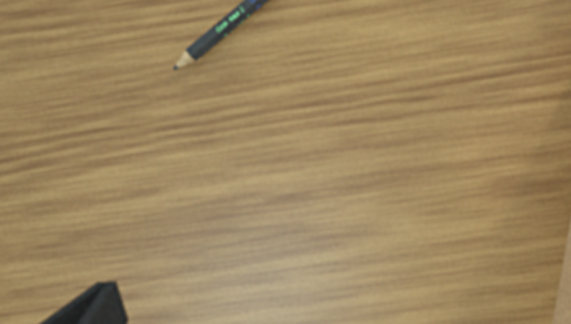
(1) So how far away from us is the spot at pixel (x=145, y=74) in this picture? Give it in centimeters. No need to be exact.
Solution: 31
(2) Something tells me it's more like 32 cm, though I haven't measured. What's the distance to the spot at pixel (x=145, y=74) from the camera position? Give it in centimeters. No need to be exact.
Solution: 31
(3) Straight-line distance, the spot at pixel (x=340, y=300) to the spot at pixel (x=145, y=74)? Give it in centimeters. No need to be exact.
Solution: 14
